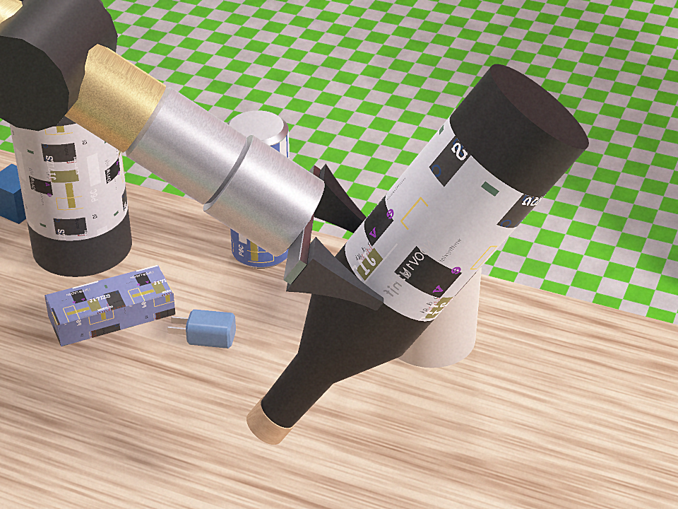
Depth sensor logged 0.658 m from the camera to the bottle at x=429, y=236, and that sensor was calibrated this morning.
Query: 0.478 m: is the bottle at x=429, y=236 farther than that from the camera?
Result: Yes
